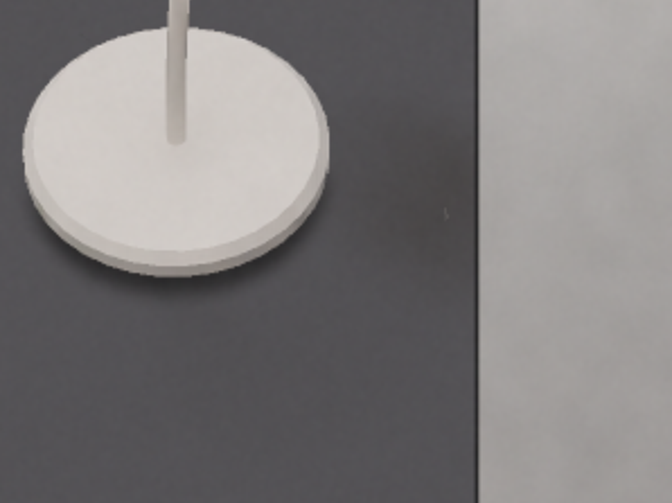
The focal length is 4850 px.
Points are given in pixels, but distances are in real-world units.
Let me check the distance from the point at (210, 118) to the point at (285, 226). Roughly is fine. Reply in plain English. That's roughly 7 cm.
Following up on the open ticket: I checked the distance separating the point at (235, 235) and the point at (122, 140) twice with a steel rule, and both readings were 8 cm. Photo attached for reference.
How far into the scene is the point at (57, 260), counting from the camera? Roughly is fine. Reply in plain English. The depth is 231 cm.
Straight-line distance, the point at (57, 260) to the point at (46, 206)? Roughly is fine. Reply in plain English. 3 cm
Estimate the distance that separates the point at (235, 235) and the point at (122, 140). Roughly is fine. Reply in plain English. I get 8 cm.
